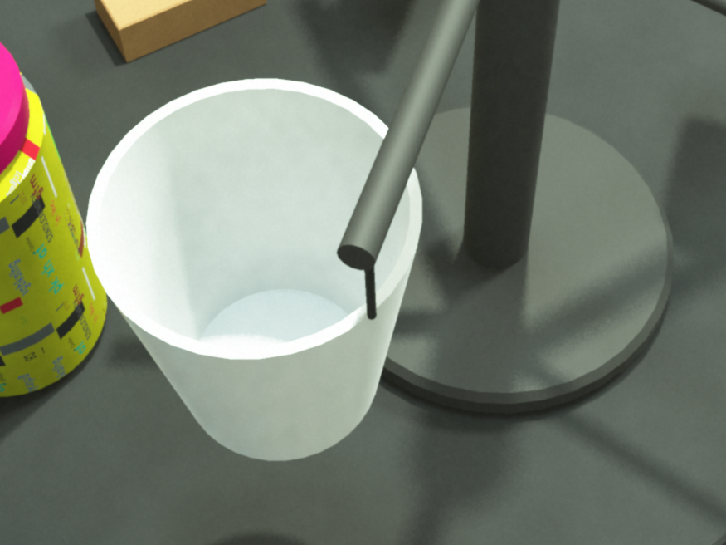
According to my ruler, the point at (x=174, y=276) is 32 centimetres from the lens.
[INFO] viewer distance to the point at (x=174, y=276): 32 centimetres.
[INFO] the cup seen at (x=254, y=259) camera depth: 33.6 centimetres.
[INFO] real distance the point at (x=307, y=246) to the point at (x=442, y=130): 14.8 centimetres.
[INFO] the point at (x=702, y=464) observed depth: 41.6 centimetres.
